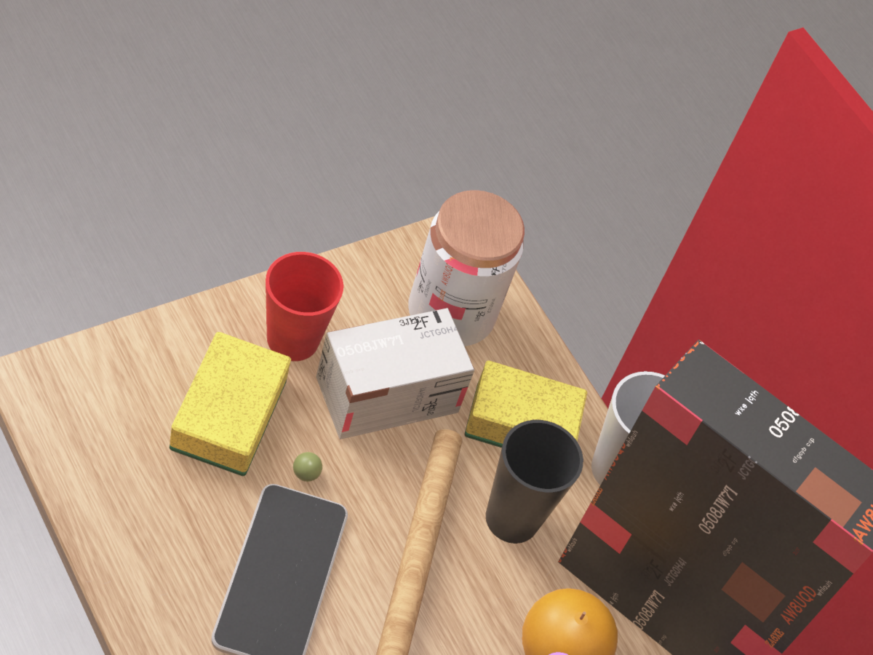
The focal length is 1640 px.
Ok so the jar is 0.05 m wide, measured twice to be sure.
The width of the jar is 0.05 m.
